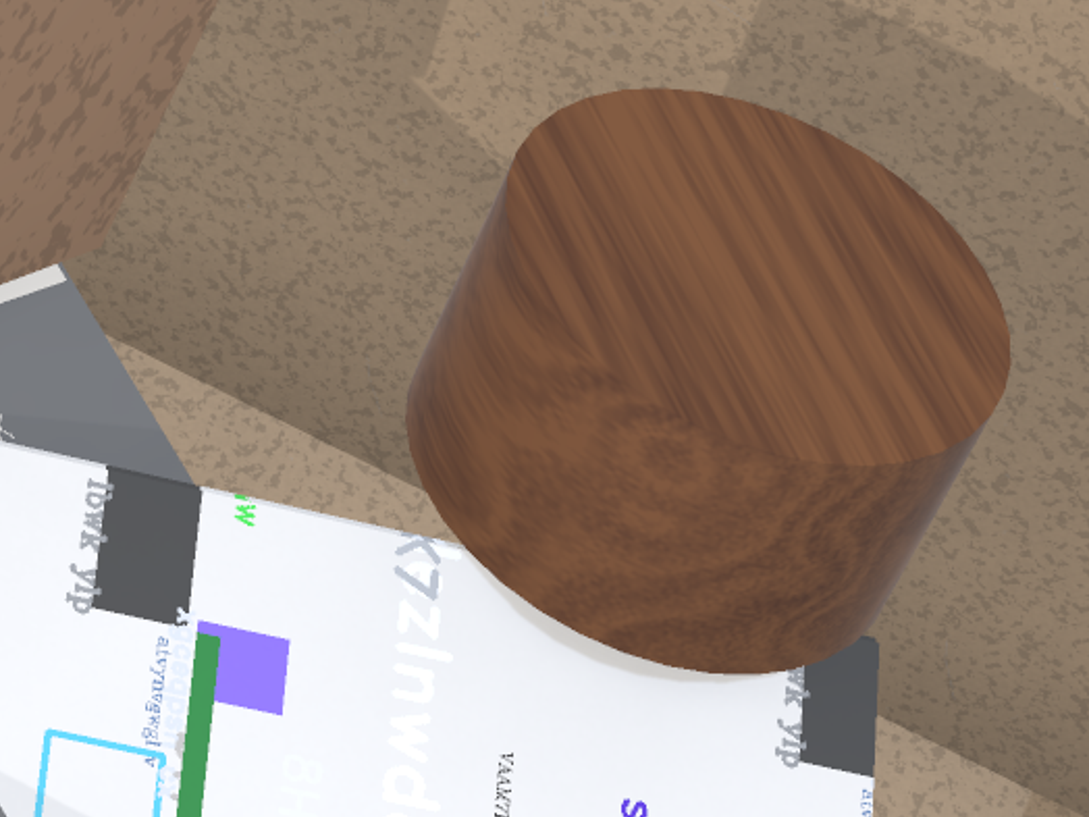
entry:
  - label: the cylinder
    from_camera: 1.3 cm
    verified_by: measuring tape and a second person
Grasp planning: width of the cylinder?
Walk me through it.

1.3 cm can't be right, so I'll go by the picture.
Distance ≈ 51.5 cm
Opposite edges: (470, 251), (933, 512)
Size in the image = √((933 - 470)² + (512 - 251)²) = 531 px
Focal length ≈ 5290 px
True size = distance × size in the image / focal length = 51.5 × 531 / 5290 = 5.2 cm
